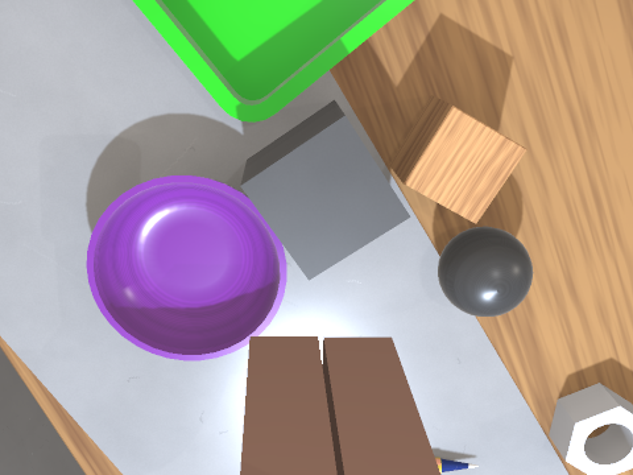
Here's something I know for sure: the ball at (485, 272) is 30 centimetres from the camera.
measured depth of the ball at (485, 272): 30 centimetres
